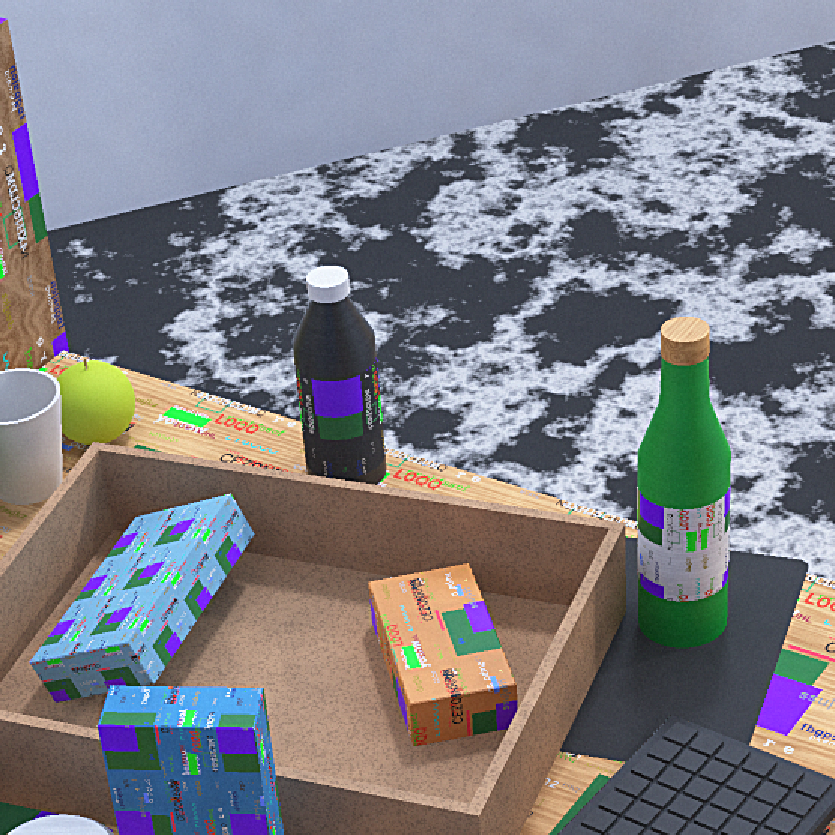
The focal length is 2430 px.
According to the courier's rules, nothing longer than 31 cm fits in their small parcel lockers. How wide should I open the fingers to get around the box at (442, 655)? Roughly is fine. 8 cm
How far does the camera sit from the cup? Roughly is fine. 180 cm
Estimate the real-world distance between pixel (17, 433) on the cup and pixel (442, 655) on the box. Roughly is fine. 40 cm
